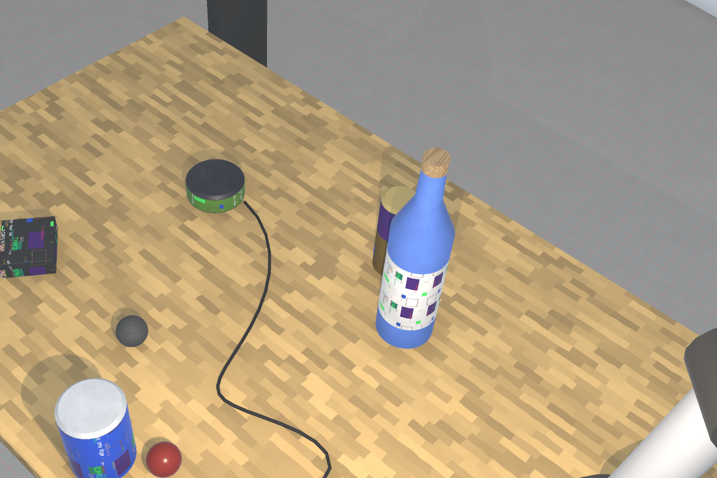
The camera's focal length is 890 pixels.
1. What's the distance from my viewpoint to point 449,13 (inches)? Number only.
119.7
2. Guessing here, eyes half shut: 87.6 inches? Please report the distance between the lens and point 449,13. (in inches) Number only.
119.7
